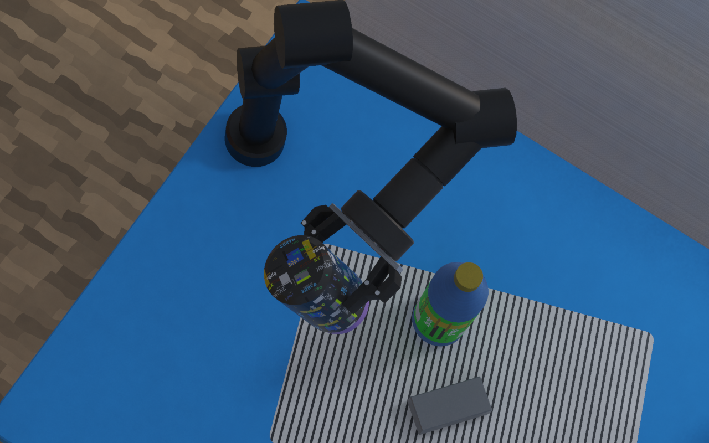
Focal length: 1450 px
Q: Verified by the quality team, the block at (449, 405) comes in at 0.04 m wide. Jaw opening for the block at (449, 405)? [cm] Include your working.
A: Actual span = 4.0 cm, as given
There's nothing to calculate: the width is 4.0 cm.
